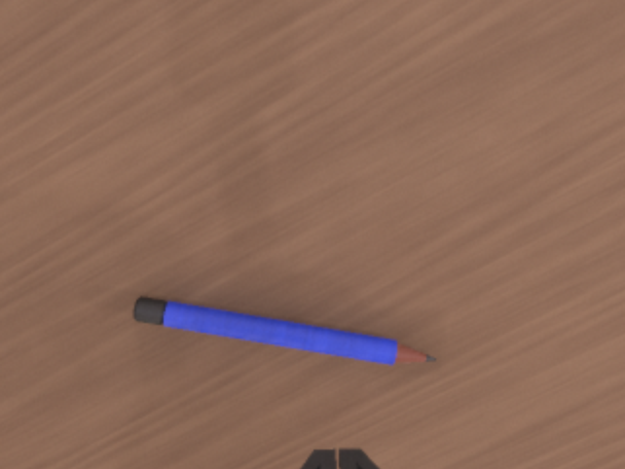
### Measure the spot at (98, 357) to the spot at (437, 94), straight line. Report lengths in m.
0.146 m.

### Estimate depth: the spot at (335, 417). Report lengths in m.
0.222 m.

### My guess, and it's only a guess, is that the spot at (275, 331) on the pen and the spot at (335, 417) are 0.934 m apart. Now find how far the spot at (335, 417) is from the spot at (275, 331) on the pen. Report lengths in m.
0.044 m.

